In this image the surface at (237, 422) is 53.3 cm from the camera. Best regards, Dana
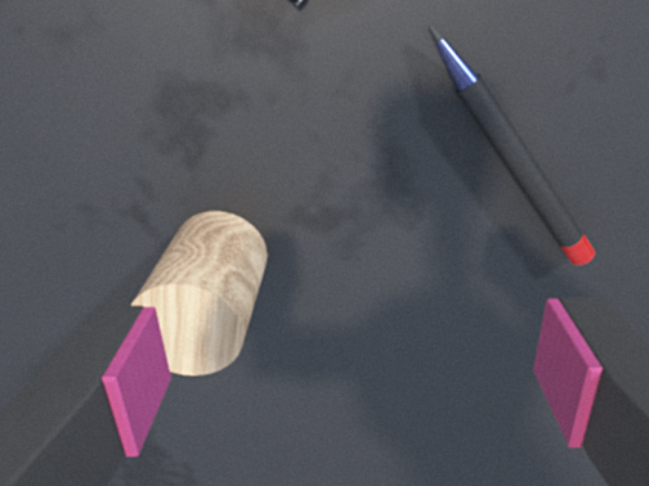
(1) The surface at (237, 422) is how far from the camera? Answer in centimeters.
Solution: 53.3 cm
